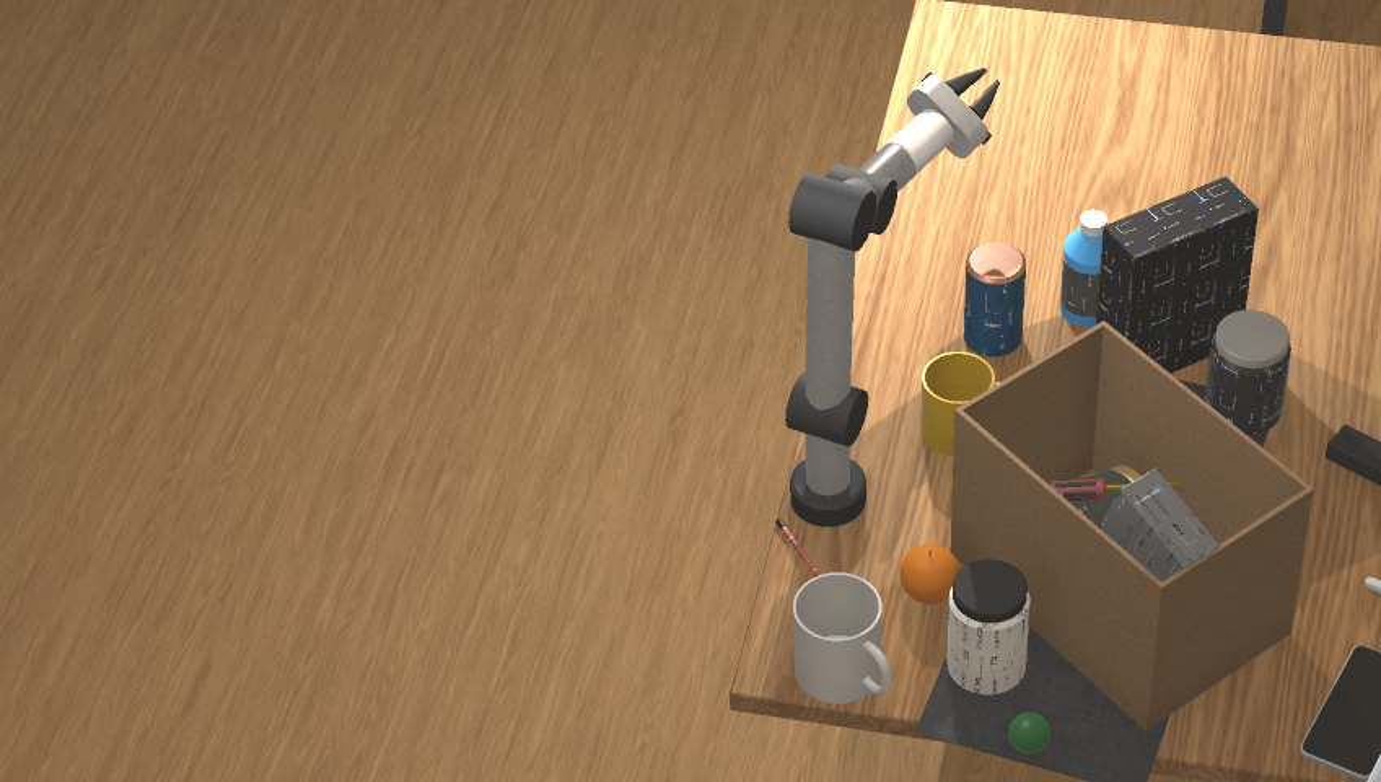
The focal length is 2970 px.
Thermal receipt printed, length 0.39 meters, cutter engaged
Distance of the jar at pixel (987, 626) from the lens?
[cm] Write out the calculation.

True span ≈ 13.9 cm
Edges: (988, 559), (988, 693)
Span in pixels = 693 − 559 = 134 px
Depth = focal length × true span / span in pixels = 2970 × 13.9 / 134 = 308.1 cm
